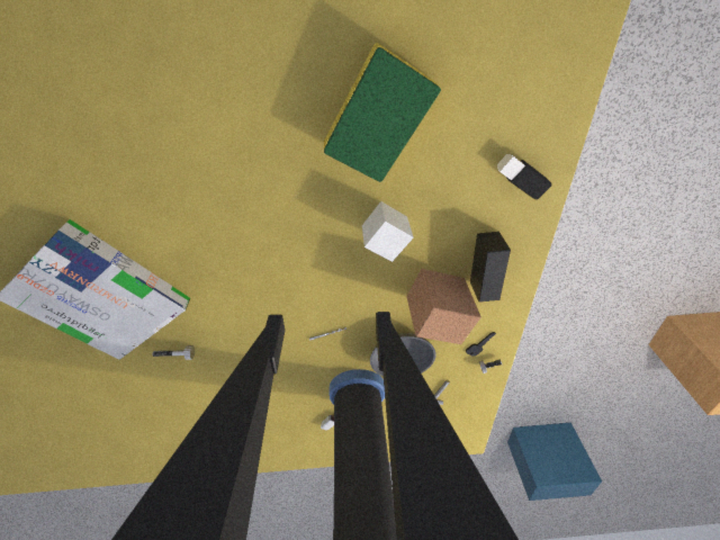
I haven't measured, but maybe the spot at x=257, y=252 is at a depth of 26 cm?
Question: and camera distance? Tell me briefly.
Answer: 44.2 cm.

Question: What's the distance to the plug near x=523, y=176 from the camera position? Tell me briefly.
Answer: Around 38.5 cm.

